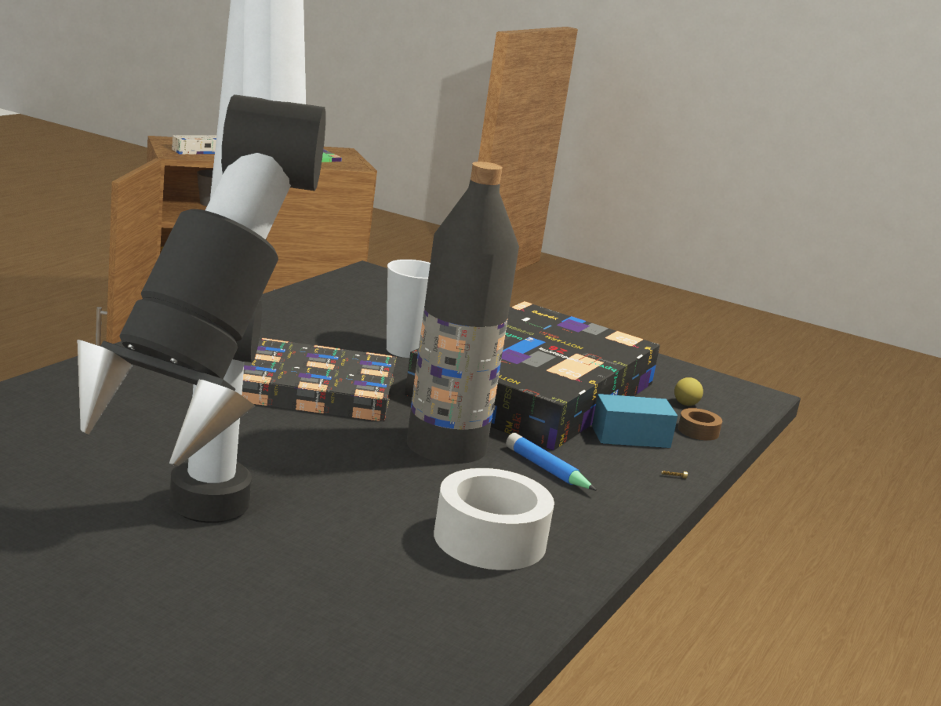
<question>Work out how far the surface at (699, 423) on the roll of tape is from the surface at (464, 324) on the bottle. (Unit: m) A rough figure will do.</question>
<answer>approx. 0.4 metres</answer>
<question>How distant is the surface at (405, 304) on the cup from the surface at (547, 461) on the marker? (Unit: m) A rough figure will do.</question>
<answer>approx. 0.3 metres</answer>
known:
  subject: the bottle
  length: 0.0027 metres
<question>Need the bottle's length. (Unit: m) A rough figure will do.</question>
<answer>Roughly 0.3 metres. The 0.0027 metres figure must have the wrong number or unit.</answer>
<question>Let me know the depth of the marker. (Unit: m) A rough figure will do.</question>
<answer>approx. 1.3 metres</answer>
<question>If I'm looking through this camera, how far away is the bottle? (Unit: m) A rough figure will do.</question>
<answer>approx. 1.3 metres</answer>
